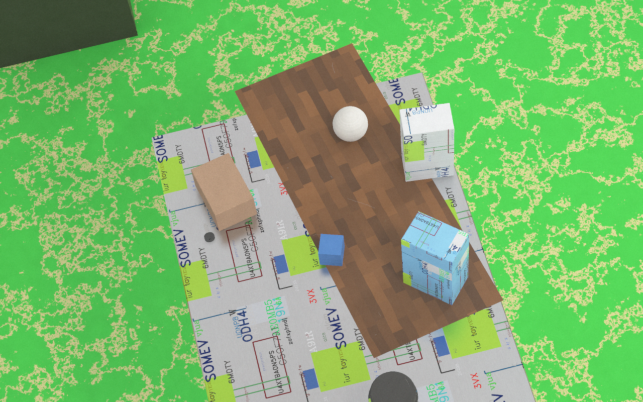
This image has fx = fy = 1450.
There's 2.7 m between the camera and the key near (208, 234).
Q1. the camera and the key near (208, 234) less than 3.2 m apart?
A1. Yes

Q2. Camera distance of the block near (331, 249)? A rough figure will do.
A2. 2.6 m

